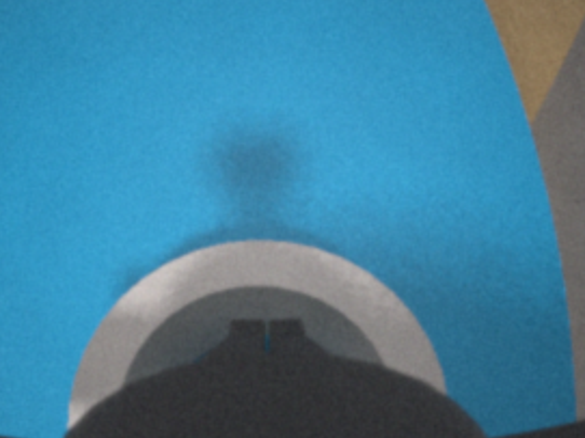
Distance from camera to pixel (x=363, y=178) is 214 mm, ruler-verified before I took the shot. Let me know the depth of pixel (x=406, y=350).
~123 mm
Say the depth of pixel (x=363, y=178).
214 mm
